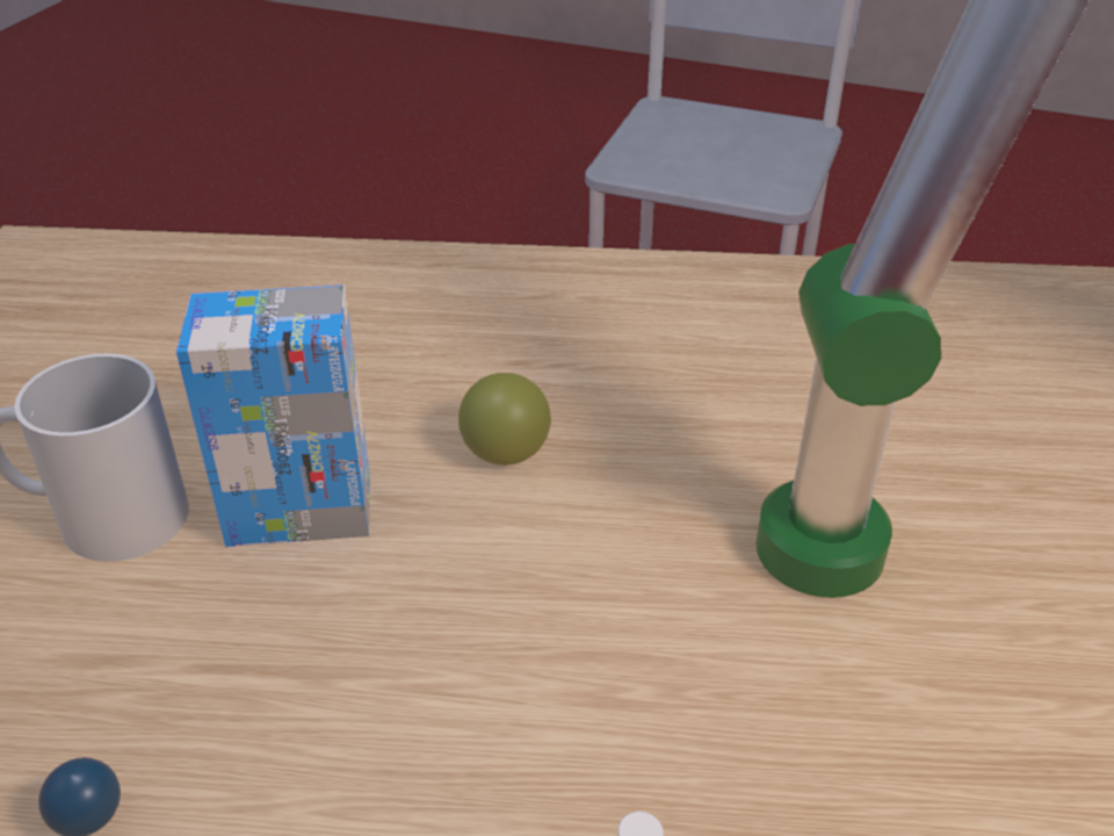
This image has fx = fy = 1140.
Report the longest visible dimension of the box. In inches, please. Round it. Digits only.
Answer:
7
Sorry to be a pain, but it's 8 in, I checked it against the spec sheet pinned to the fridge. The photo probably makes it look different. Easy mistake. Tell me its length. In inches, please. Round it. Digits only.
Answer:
8
